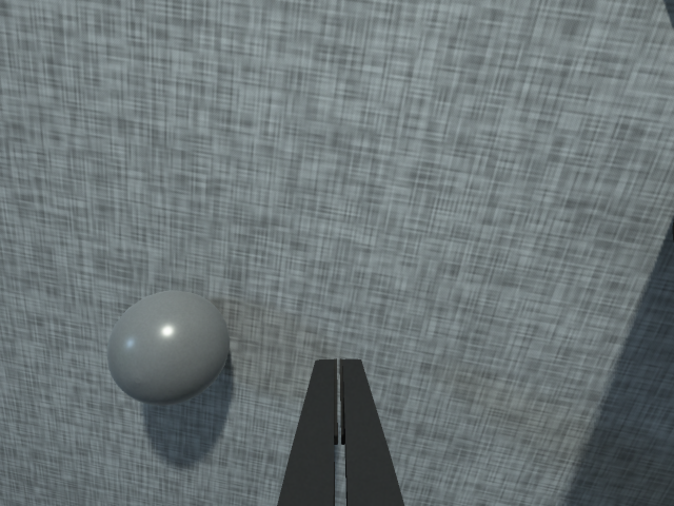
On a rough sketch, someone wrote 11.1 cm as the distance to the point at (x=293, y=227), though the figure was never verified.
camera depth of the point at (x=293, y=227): 14.5 cm
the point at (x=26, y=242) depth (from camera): 16.1 cm
